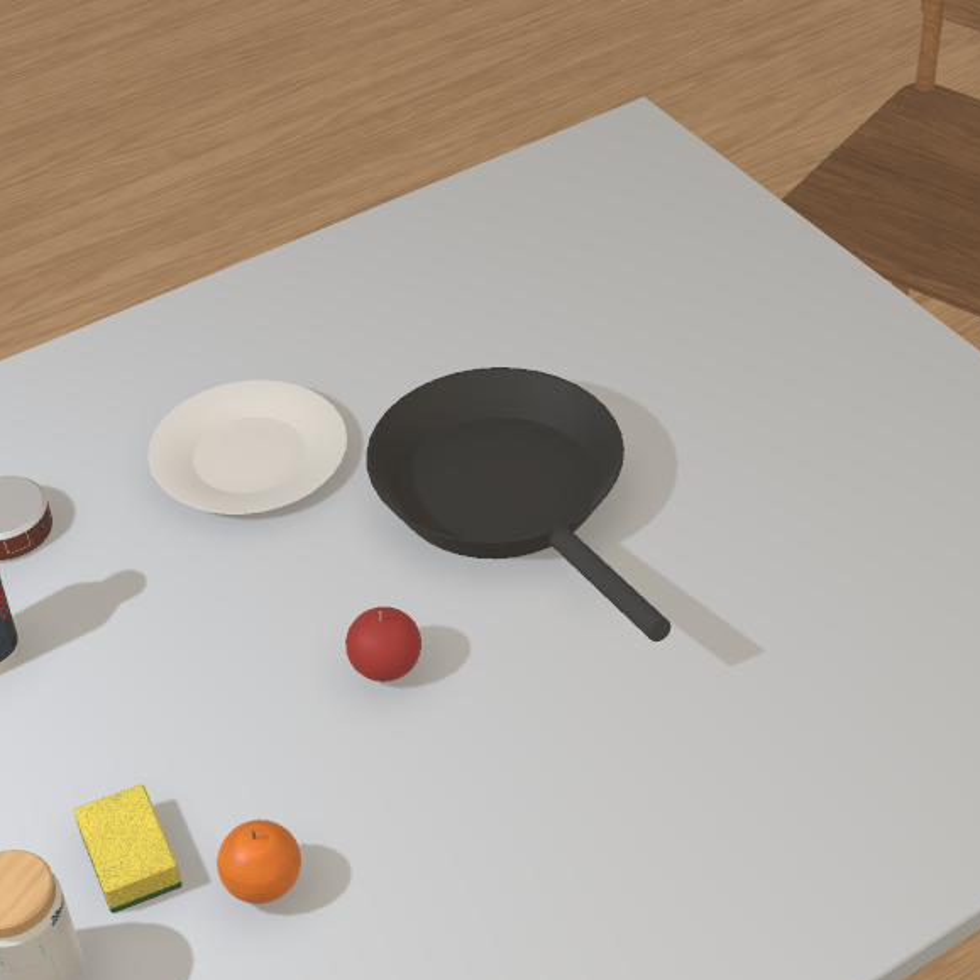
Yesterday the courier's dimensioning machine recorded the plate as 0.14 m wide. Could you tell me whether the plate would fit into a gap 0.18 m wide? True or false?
true
